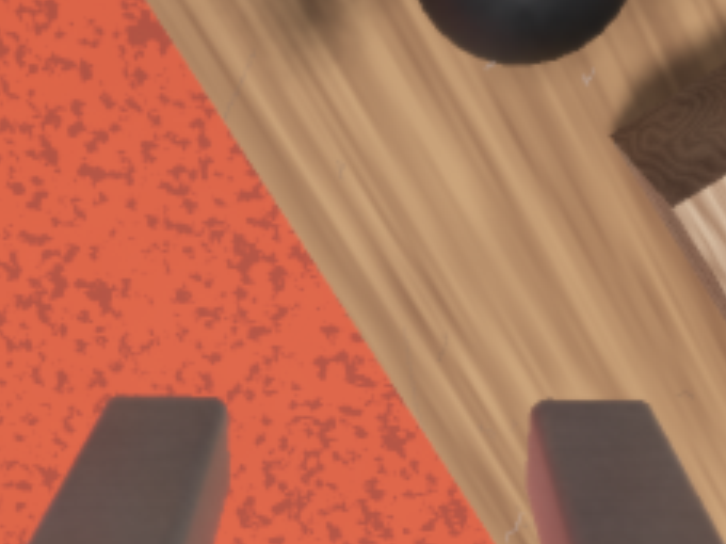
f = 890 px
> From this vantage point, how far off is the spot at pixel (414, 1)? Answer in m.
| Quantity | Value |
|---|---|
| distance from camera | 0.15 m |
Based on your figure, 0.15 m.
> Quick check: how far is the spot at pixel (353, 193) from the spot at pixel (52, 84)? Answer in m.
I get 0.057 m.
